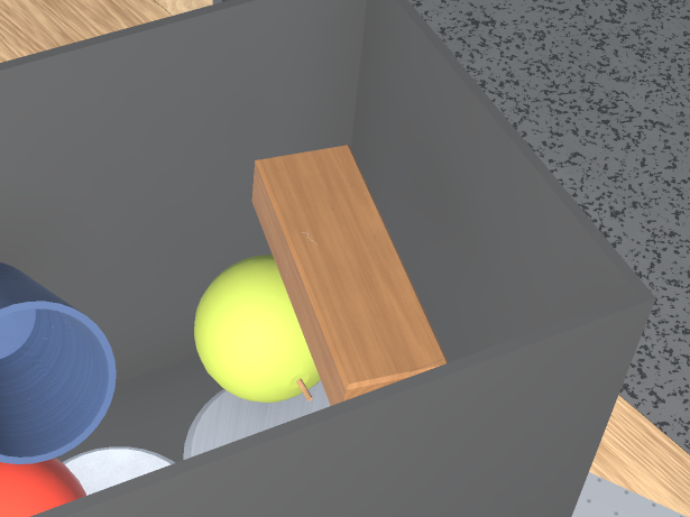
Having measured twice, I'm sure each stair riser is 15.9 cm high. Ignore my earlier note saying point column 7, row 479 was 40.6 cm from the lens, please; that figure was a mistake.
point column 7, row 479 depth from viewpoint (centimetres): 53.3
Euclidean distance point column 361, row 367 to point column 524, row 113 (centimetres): 142.9
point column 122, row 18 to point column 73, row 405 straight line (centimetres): 40.3
